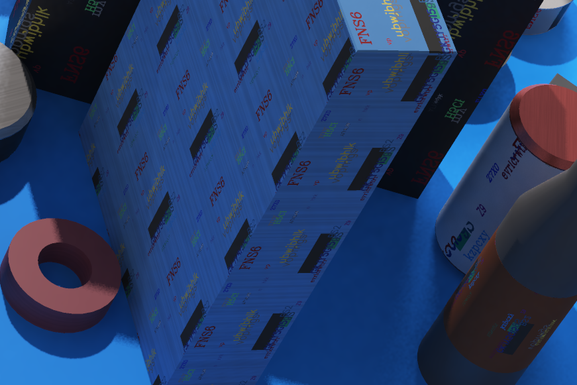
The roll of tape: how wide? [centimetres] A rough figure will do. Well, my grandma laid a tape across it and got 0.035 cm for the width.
0.035 cm can't be right. It looks like about 7 cm.

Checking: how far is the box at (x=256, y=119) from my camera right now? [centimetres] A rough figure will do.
143 cm

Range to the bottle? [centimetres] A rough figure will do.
152 cm

